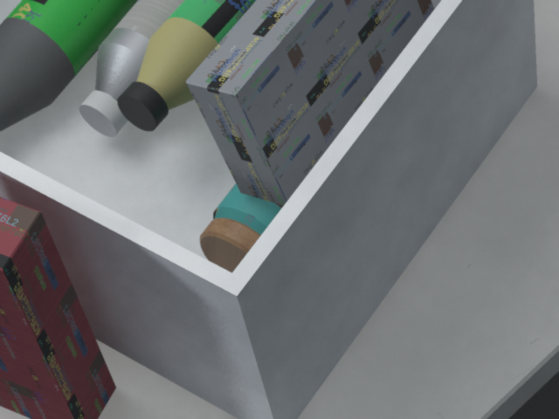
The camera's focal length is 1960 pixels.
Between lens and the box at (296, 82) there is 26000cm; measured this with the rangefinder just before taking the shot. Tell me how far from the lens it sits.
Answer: Roughly 113.6cm. The 26000cm figure must have the wrong number or unit.
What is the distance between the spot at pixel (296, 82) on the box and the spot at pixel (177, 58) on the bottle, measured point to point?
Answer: 10.8cm
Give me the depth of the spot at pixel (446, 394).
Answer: 116.8cm
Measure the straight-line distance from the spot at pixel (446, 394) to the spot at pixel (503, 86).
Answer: 20.1cm
